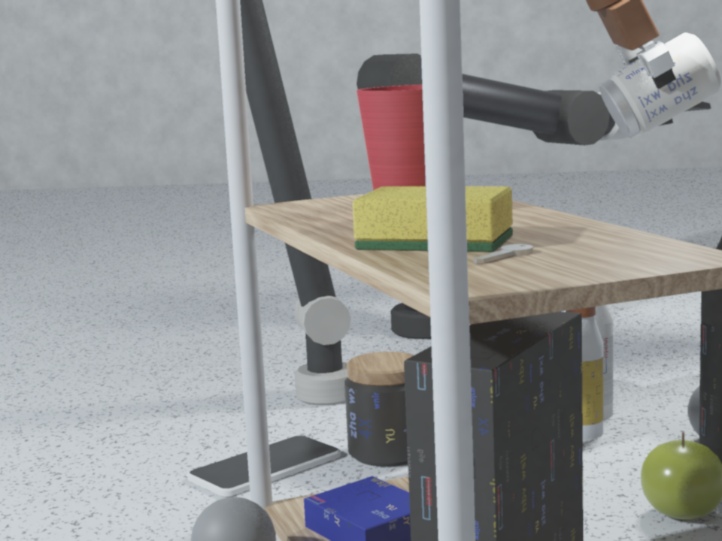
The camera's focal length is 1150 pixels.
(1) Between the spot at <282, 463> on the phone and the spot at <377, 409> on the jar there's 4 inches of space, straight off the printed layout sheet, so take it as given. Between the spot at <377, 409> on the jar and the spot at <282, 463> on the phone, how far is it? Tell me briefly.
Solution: It comes to 4 inches.
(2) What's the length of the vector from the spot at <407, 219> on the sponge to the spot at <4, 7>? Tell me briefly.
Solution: I get 110 inches.
